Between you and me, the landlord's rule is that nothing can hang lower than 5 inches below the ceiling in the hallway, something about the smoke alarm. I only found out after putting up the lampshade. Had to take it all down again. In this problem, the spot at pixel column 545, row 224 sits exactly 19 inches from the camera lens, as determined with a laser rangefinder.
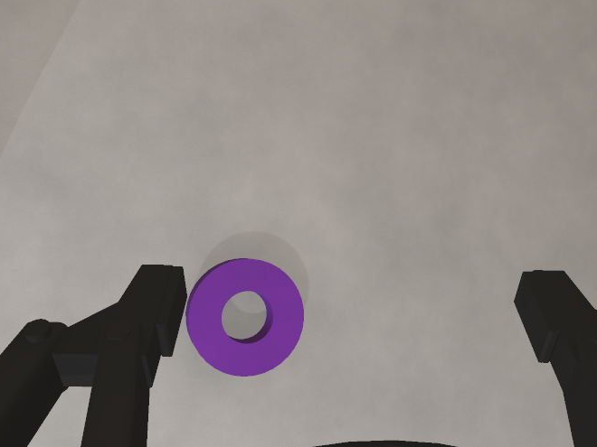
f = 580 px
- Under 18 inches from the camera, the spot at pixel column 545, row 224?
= Nope.
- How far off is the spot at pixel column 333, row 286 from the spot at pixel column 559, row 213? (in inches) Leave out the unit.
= 8
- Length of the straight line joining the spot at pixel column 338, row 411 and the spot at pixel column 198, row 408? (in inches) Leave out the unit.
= 4
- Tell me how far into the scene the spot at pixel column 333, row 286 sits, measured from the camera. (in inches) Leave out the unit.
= 17
